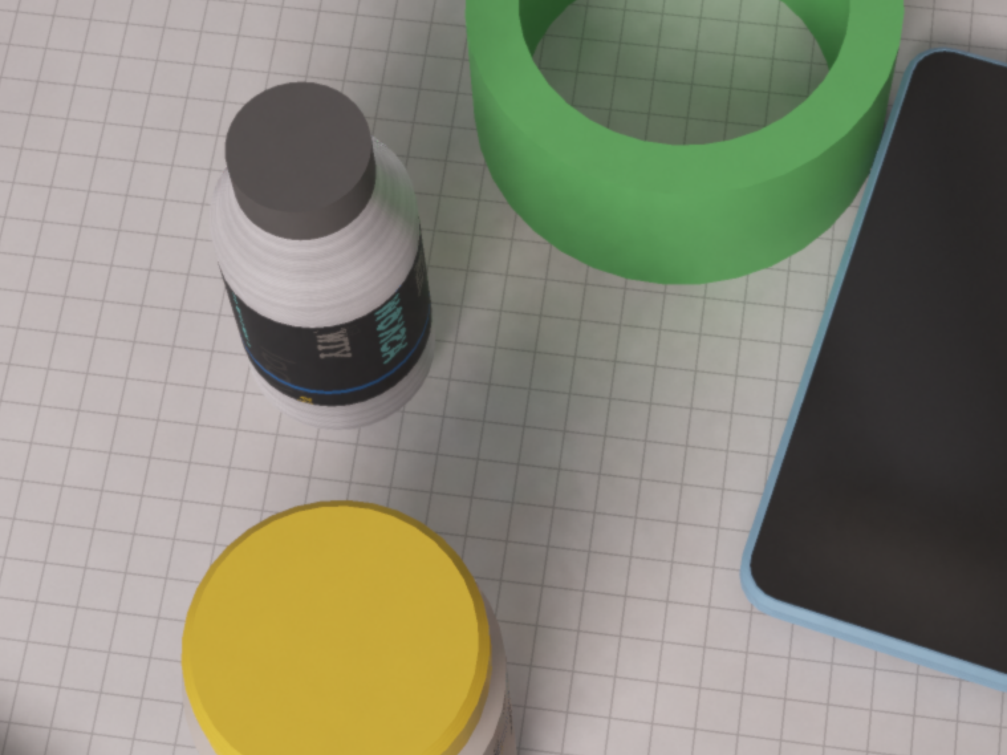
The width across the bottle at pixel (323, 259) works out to 4.3 cm.
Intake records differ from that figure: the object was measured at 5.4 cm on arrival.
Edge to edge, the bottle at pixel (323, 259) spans 5.4 cm.
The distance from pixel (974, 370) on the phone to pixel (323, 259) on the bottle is 20.2 cm.
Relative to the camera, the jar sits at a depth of 62.4 cm.
